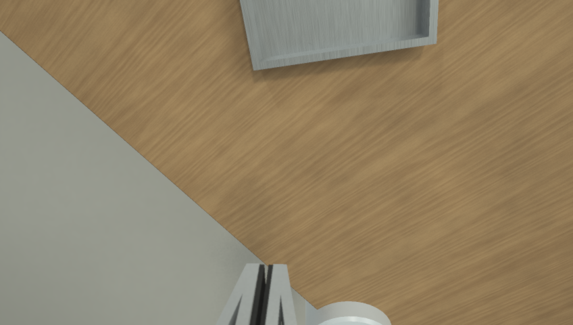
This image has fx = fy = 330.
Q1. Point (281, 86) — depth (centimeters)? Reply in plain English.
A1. About 23.2 centimeters.

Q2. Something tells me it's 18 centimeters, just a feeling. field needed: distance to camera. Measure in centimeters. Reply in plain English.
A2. Depth: 23.2 centimeters.

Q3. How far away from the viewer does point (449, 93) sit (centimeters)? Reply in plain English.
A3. Close to 22.7 centimeters.

